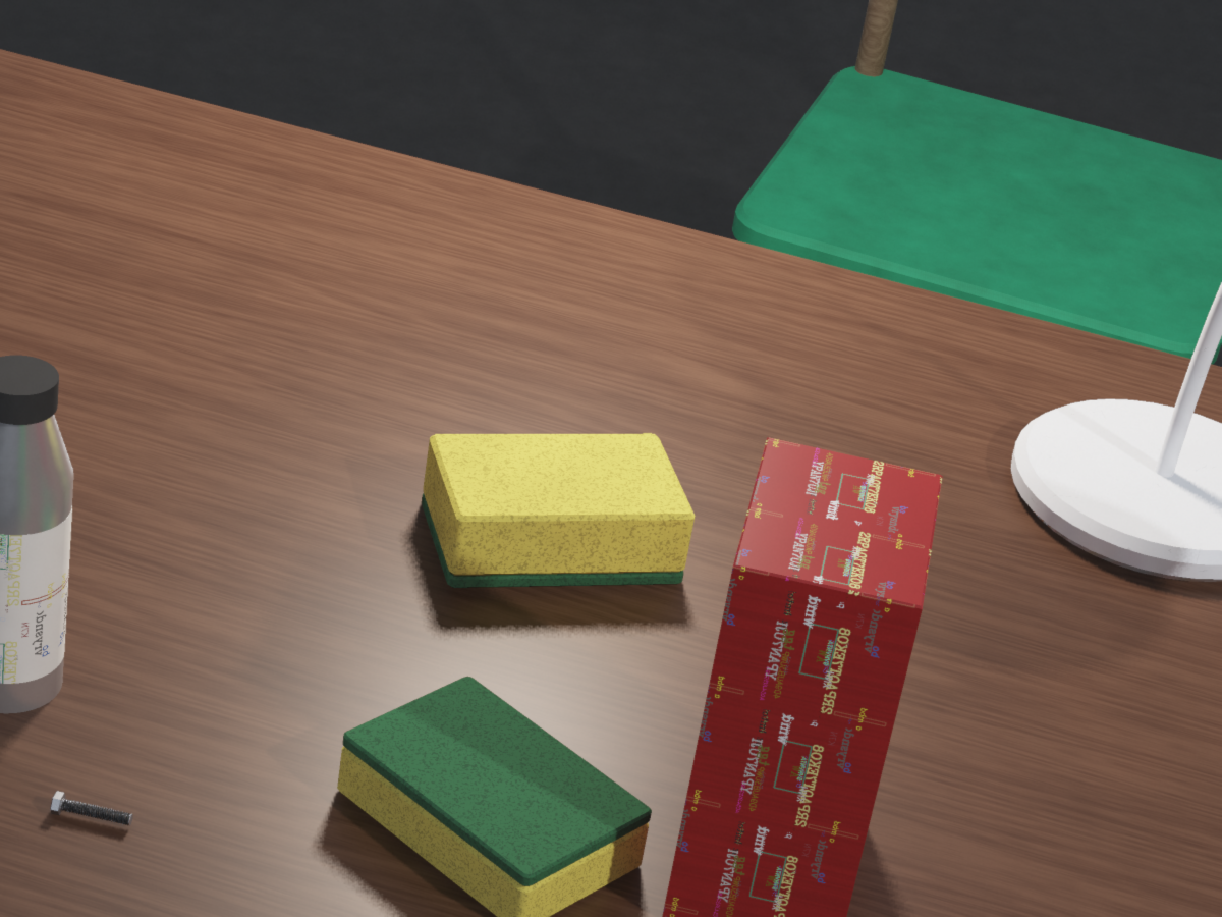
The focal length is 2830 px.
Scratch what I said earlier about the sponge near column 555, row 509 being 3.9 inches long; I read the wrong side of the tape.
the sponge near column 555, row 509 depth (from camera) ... 49.1 inches
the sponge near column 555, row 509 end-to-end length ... 4.8 inches
